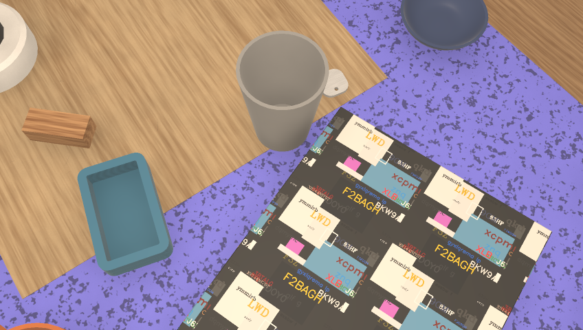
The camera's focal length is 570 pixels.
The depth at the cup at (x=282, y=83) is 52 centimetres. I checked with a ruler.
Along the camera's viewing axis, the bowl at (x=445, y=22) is 58.9 centimetres out.
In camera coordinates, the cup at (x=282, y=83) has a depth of 52 centimetres.
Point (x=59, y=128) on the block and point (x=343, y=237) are 27.4 centimetres apart.
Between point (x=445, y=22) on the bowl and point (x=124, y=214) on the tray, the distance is 37 centimetres.
